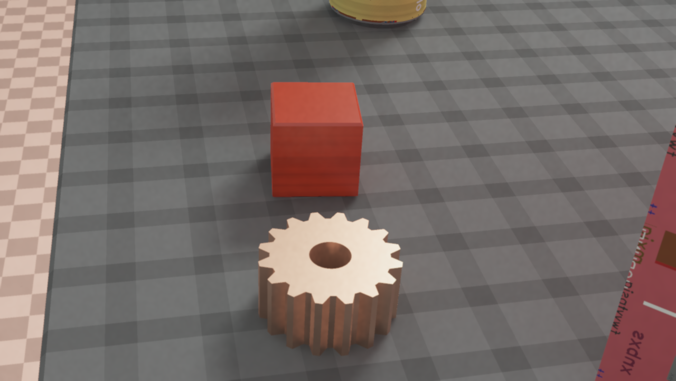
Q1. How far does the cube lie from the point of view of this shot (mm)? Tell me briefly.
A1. The depth is 314 mm.

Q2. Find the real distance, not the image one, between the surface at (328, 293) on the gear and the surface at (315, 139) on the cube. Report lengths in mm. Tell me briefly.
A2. Roughly 78 mm in a straight line.

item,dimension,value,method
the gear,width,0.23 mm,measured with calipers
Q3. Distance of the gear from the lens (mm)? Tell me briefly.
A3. 253 mm from the camera.

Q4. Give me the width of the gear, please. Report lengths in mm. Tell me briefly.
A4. About 43 mm, going by the photo. Is 0.23 mm a typo?

